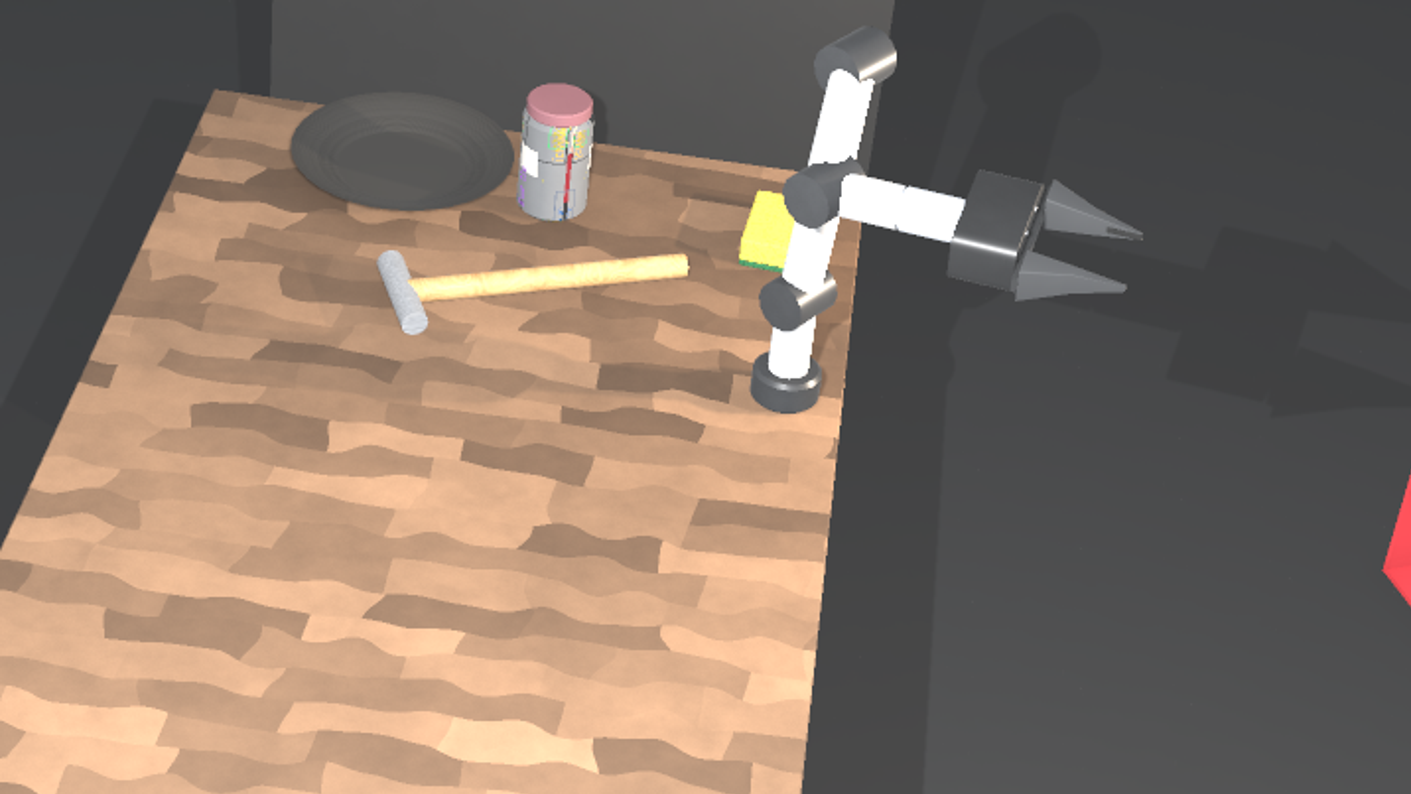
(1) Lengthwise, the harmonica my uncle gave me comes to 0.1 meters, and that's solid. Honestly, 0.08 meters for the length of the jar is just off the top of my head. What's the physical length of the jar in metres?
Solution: 0.14 m
